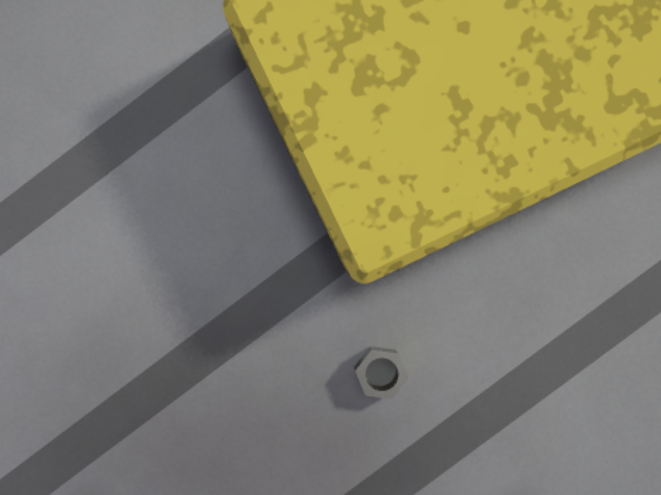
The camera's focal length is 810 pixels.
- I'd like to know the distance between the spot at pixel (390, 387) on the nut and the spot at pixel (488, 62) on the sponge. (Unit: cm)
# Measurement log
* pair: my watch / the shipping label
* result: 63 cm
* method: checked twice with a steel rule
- 6.8 centimetres.
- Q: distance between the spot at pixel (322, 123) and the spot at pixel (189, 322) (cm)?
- 5.5 centimetres.
